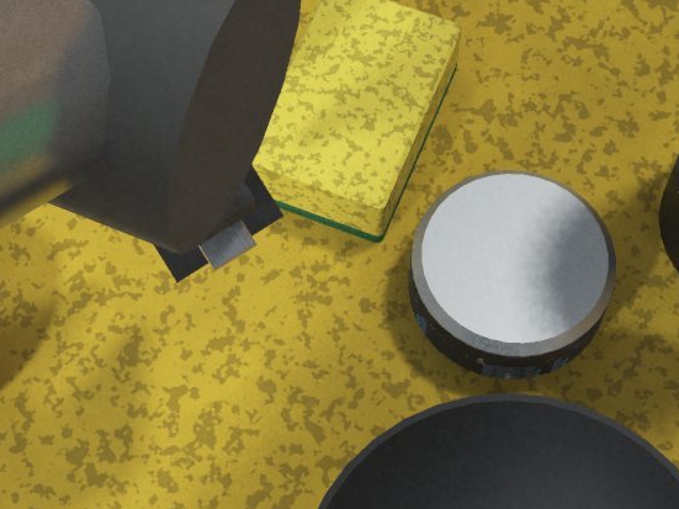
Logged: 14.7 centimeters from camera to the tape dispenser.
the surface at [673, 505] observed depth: 61.7 centimeters
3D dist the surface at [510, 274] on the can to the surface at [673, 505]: 11.5 centimeters
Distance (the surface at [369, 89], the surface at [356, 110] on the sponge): 1.2 centimeters
